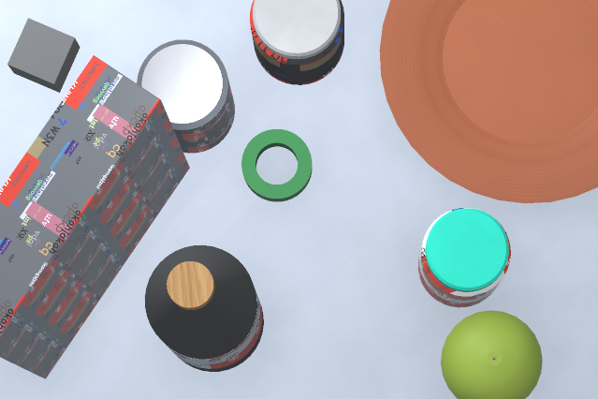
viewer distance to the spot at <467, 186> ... 1.9 metres.
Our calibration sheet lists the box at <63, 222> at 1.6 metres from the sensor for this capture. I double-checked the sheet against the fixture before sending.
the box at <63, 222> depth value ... 1.6 metres.
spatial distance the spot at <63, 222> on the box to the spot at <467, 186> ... 0.41 metres.
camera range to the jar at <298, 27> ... 1.82 metres.
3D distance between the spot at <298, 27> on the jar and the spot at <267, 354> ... 0.26 metres.
